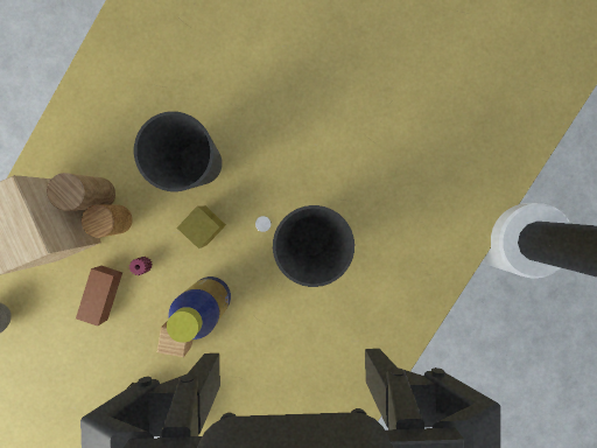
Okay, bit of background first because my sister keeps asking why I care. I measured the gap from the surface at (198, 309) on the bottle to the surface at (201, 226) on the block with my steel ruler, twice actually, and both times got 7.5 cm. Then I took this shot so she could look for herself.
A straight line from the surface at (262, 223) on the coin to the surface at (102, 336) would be 19.5 cm long.
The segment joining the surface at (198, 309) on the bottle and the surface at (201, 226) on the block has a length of 7.5 cm.
